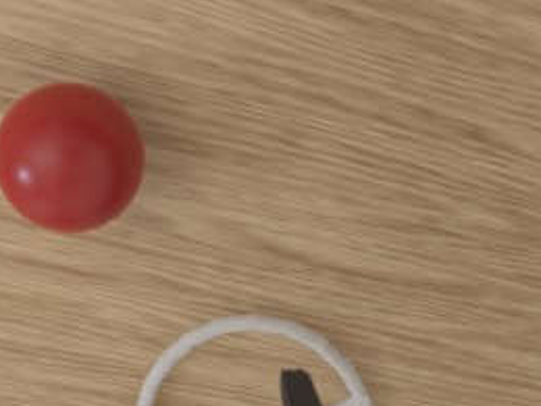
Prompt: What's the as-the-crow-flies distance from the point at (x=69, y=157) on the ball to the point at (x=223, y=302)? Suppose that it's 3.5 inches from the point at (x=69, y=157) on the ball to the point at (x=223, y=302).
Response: Straight-line distance, the point at (x=69, y=157) on the ball to the point at (x=223, y=302): 3.5 inches.

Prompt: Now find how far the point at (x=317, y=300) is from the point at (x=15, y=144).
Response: The segment joining the point at (x=15, y=144) and the point at (x=317, y=300) has a length of 4.5 inches.

